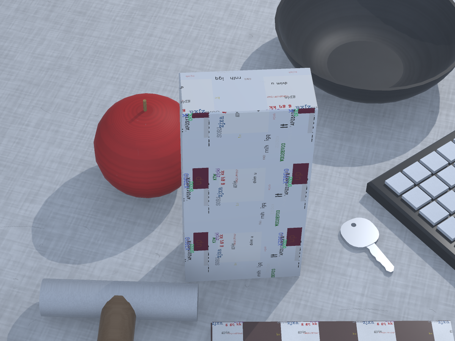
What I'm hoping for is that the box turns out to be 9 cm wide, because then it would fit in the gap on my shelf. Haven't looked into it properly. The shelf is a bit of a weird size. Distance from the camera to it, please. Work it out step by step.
Actual size ~ 8.6 cm
Edges: (181, 176), (310, 173)
Apparent size = sqrt((310 - 181)**2 + (176 - 173)**2) = 129 px
Focal length ~ 1060 px
Distance from the camera = focal length * actual size / apparent size = 1060 * 8.6 / 129 = 70.7 cm
